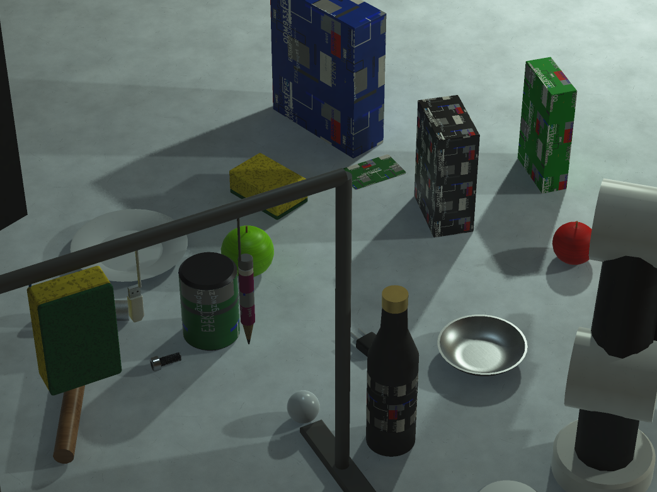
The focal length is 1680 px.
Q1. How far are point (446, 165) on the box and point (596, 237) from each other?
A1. Approximately 0.47 m

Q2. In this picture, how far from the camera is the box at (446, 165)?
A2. Approximately 2.27 m

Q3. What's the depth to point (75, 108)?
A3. Approximately 2.6 m

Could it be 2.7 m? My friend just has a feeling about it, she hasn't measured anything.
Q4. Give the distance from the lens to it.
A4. Approximately 2.6 m

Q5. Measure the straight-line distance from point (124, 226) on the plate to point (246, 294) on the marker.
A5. Approximately 0.65 m

